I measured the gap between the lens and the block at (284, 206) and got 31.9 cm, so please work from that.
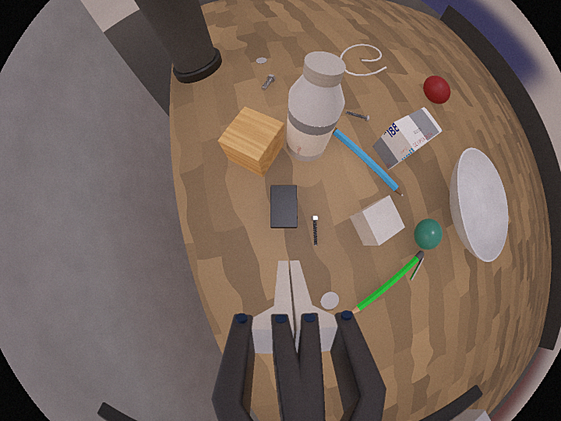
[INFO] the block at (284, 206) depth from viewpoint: 31.9 cm
